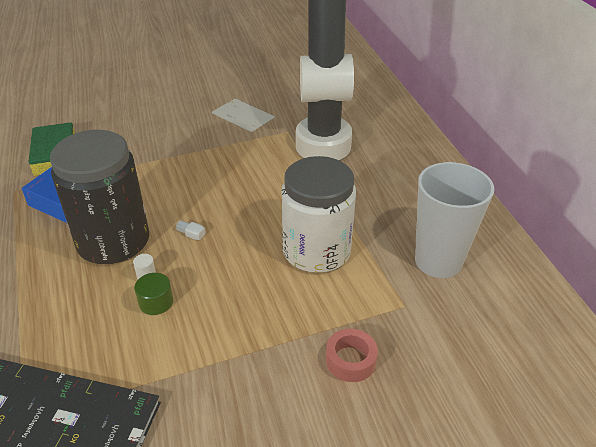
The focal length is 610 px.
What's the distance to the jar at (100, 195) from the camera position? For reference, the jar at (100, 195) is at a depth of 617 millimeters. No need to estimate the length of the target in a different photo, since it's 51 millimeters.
That's 617 millimeters.
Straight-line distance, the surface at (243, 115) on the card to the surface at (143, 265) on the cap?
Straight line: 356 millimeters.
